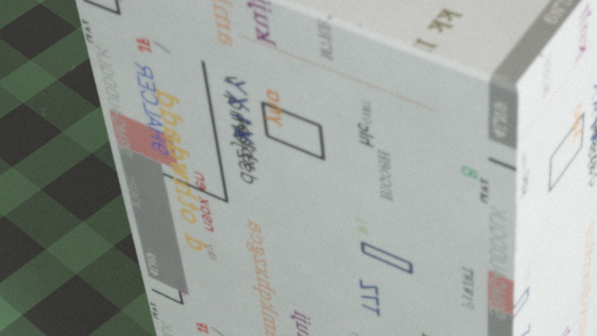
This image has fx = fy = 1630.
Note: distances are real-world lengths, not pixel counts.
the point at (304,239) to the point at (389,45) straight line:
0.06 meters.
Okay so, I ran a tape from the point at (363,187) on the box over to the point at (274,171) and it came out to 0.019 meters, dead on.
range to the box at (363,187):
0.268 meters.
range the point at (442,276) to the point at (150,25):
0.064 meters.
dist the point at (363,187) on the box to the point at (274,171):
0.019 meters.
